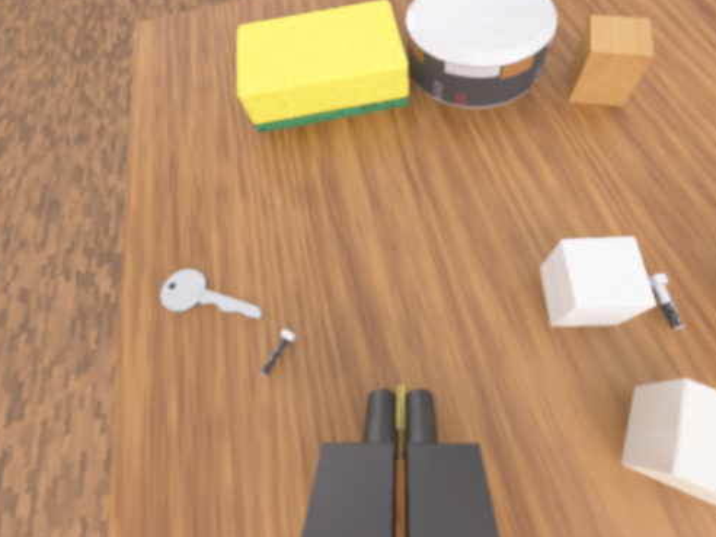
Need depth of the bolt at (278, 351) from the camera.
0.161 m

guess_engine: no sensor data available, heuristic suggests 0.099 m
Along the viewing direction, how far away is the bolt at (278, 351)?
0.161 m

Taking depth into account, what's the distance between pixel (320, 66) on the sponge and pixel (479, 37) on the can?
0.088 m

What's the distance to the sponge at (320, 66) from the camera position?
0.2 m

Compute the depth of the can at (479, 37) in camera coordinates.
0.181 m

